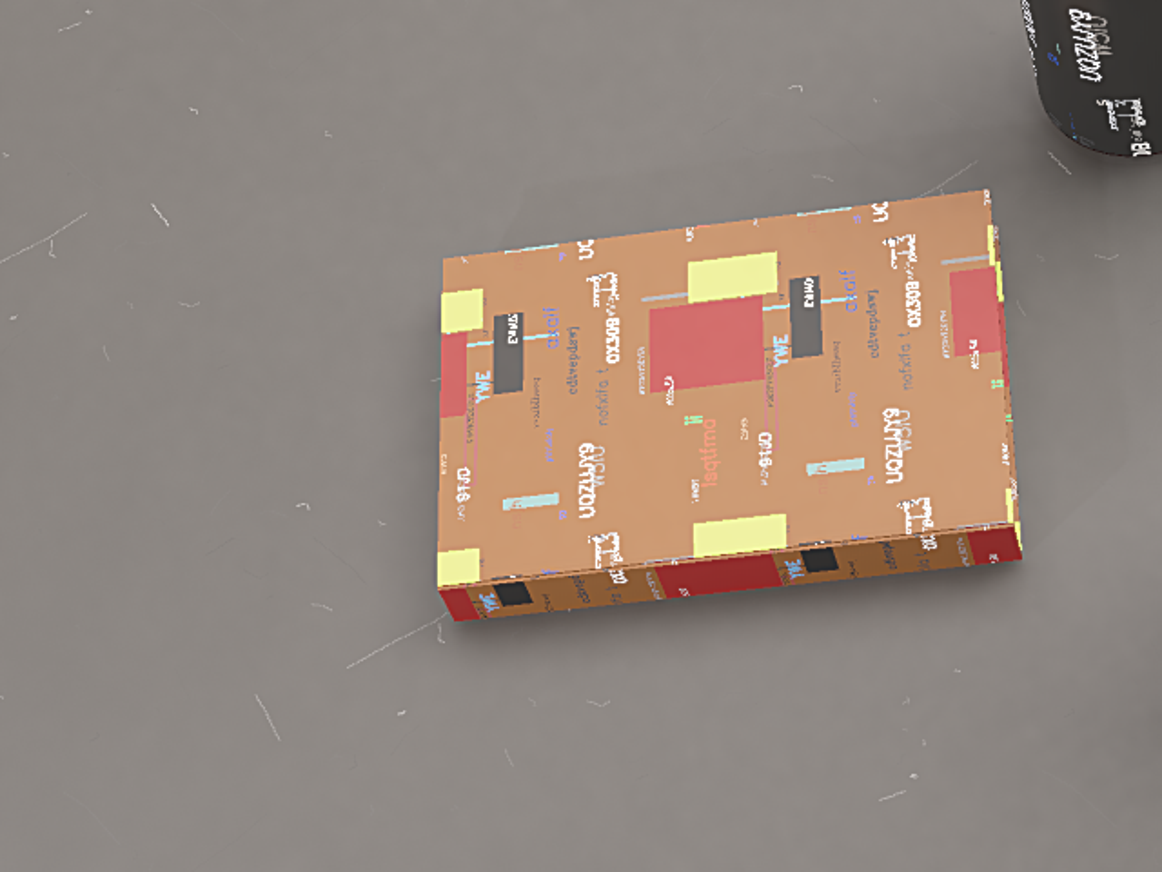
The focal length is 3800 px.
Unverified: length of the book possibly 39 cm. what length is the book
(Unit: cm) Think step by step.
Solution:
Depth ≈ 118.1 cm
Opposite edges: (440, 436), (1008, 374)
Apparent size = √((1008 - 440)² + (436 - 374)²) = 571 px
Actual size = depth · apparent size / focal length = 118.1 · 571 / 3800 = 17.7 cm
